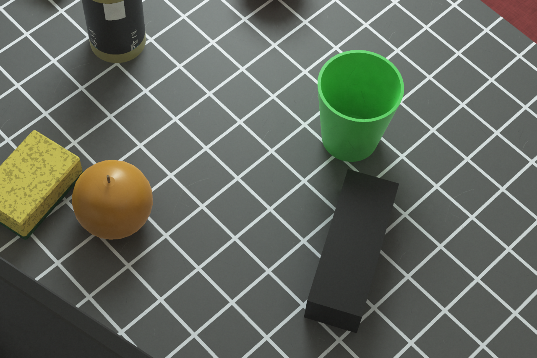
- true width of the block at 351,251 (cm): 5
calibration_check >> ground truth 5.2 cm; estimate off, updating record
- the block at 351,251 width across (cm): 5.2
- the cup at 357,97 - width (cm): 7.9
